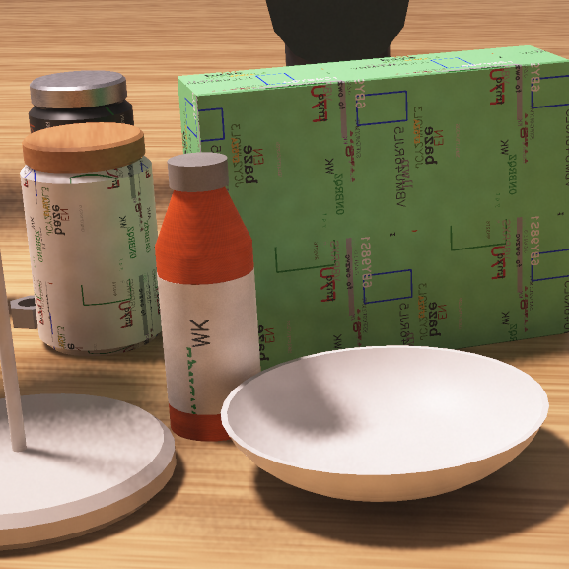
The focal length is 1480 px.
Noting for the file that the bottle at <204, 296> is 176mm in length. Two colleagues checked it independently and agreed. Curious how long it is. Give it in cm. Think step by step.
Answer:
Physical span ~ 17.6 cm (as stated)
Answer: 17.6 cm
